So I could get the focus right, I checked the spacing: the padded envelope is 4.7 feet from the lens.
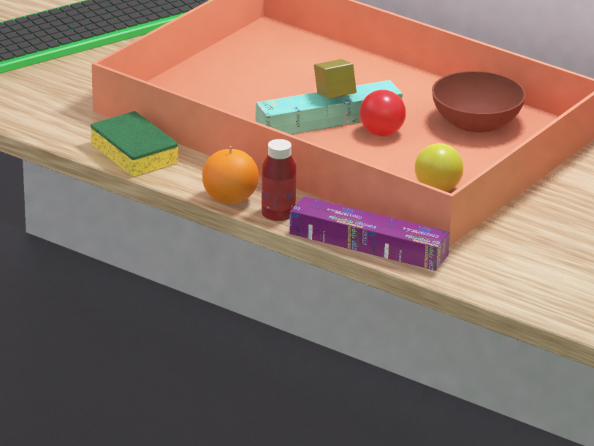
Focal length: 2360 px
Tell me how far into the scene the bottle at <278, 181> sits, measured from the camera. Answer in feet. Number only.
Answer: 10
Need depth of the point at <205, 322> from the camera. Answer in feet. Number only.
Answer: 13.4
